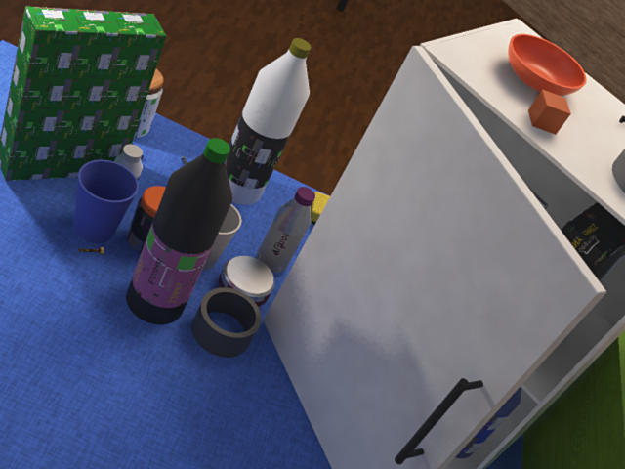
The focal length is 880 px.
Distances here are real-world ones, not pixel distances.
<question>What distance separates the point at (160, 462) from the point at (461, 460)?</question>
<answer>18 inches</answer>
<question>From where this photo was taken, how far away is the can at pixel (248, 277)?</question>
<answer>53.6 inches</answer>
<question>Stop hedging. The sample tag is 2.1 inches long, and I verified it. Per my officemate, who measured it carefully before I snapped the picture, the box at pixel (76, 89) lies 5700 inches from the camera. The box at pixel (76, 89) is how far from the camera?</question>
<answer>5700 inches can't be right. It looks like about 50.6 inches.</answer>
